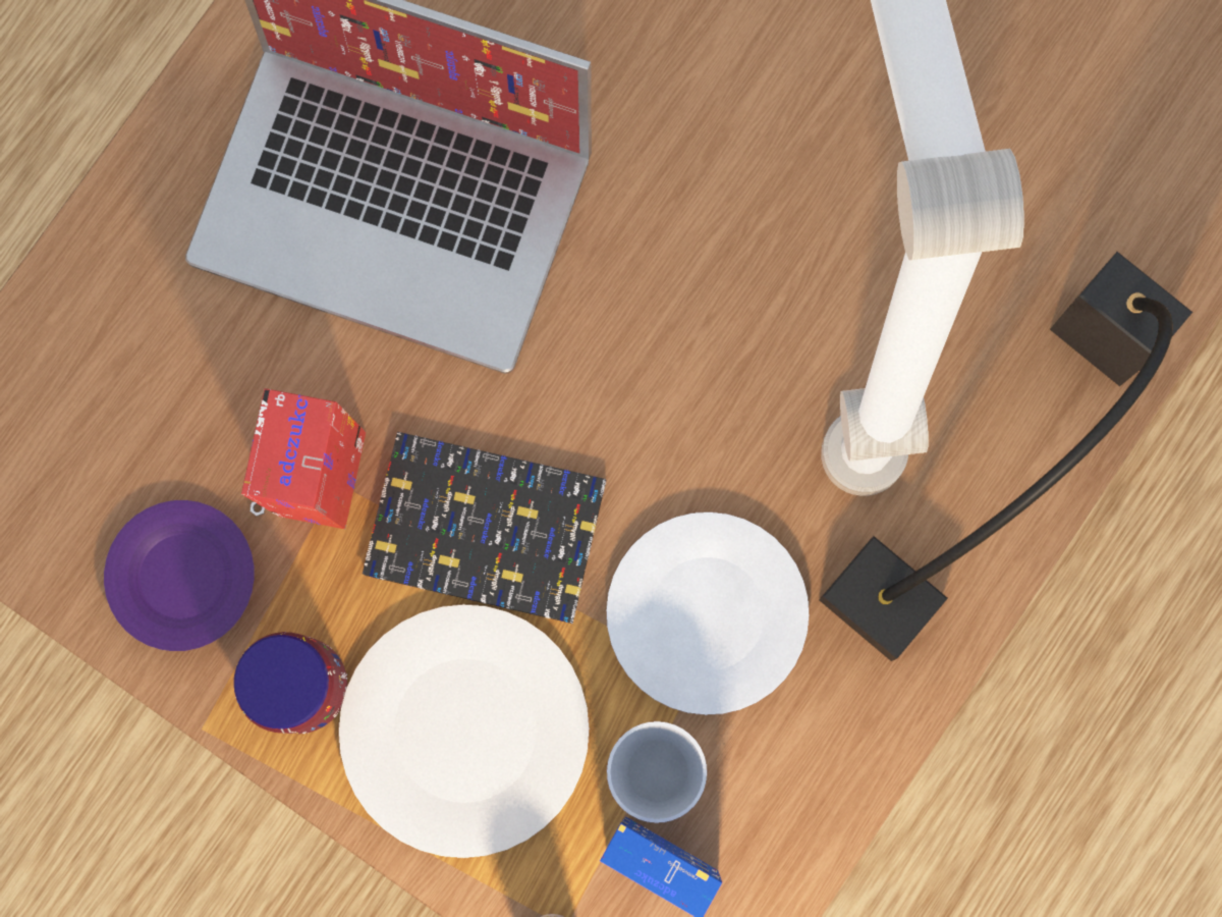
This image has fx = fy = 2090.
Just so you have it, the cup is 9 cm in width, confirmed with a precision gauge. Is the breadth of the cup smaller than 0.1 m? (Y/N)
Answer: Y.
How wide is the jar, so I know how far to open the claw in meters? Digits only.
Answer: 0.11
